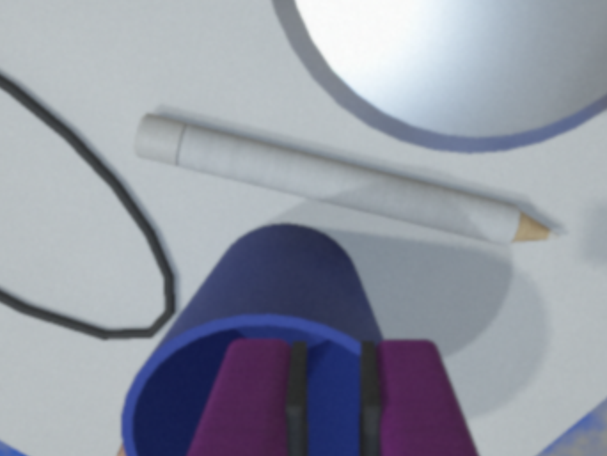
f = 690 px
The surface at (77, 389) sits 0.28m from the camera.
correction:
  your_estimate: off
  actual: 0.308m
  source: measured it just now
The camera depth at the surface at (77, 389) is 0.308m.
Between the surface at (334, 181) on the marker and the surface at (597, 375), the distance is 0.149m.
